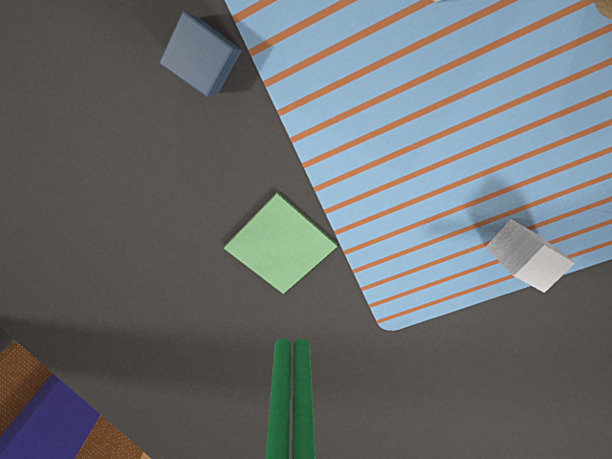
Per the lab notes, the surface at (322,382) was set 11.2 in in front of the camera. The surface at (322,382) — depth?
11.2 in
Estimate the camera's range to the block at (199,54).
6.1 in
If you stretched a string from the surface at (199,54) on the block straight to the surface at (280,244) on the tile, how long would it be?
4.6 in
